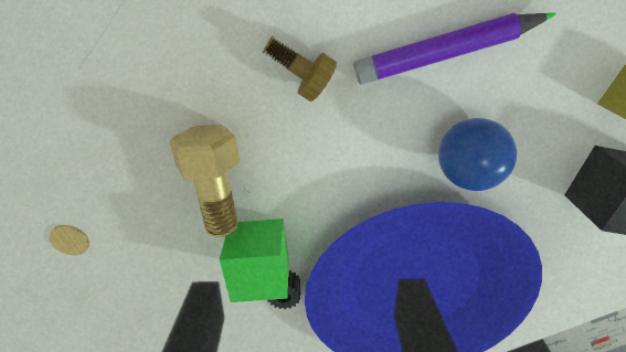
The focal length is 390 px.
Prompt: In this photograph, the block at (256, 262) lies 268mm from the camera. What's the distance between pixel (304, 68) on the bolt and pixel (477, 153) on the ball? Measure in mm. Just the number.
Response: 113

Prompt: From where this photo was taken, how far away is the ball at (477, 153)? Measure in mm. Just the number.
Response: 227

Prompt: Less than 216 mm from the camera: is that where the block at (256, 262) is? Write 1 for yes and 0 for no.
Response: 0

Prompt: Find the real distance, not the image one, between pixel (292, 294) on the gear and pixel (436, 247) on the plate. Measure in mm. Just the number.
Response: 122

